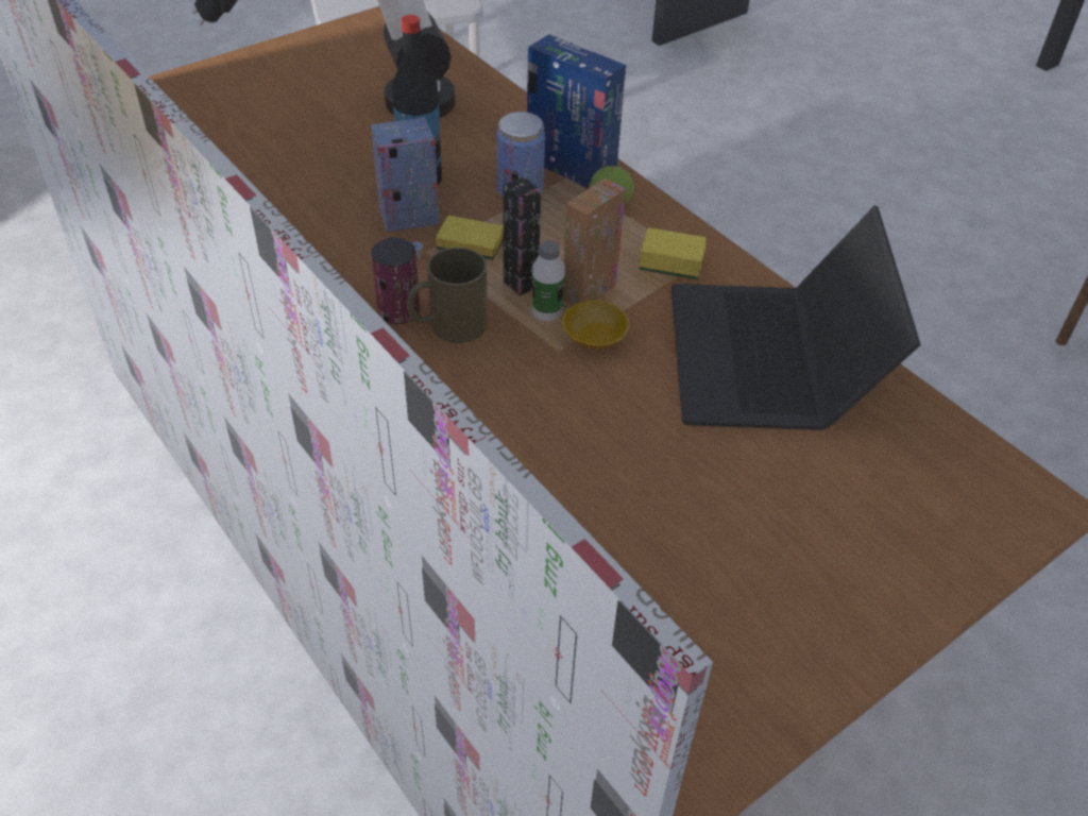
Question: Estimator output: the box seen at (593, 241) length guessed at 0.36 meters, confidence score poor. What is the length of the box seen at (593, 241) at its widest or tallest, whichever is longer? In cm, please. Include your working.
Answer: Depth: about 167.1 cm
Edge pixels: (586, 300), (597, 183)
Size in the image = sqrt((597 - 586)^2 + (300 - 183)^2) = 118 px
Focal length: about 1100 px
Actual size = depth * size in the image / focal length = 167.1 * 118 / 1100 = 17.9 cm
